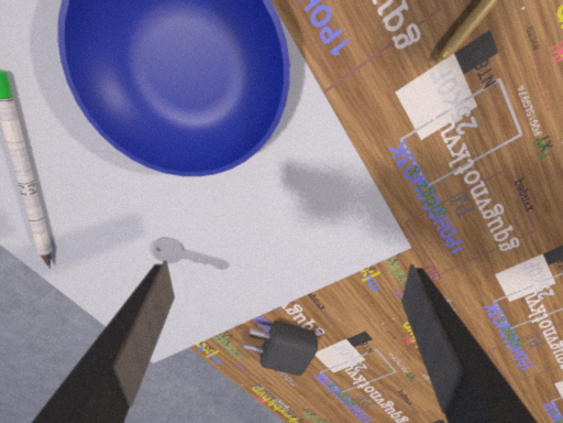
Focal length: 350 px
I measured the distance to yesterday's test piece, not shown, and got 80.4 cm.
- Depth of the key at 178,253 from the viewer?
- 25.2 cm
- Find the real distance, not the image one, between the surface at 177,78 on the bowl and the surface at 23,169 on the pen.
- 11.6 cm
